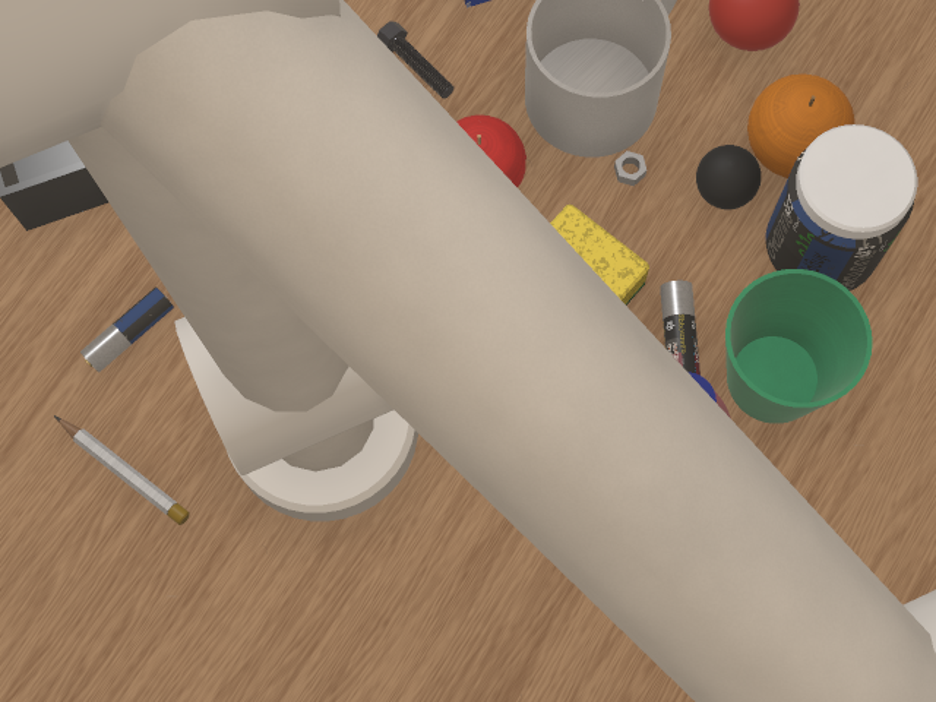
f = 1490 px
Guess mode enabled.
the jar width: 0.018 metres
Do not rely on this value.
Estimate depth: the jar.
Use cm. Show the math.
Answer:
Real span ≈ 7.3 cm
Edge pixels: (787, 182), (900, 231)
Apparent span = sqrt((900 - 787)^2 + (231 - 182)^2) = 123 px
Distance = focal length * real span / apparent span = 1490 * 7.3 / 123 = 88.4 cm
